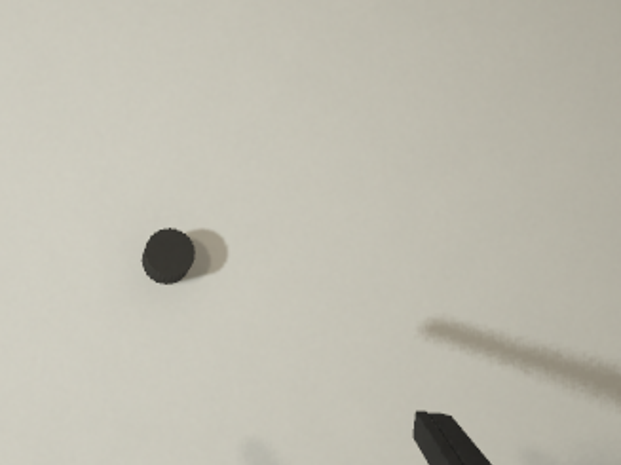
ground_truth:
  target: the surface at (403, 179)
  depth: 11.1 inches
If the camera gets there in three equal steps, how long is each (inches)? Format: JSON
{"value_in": 3.7}
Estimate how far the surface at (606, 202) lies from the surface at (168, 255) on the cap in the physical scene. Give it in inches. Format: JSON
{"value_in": 8.1}
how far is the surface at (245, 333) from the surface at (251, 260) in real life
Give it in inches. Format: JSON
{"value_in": 1.1}
